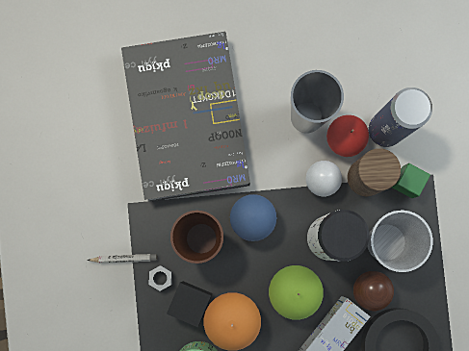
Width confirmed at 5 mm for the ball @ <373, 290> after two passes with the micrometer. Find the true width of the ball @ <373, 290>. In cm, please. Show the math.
5 mm can't be right, so I'll go by the picture.
Depth ≈ 79.6 cm
Endpoints: (353, 290), (393, 290)
Size in the image = 393 − 353 = 40 px
Focal length ≈ 570 px
Physical size = depth × size in the image / focal length = 79.6 × 40 / 570 = 5.6 cm
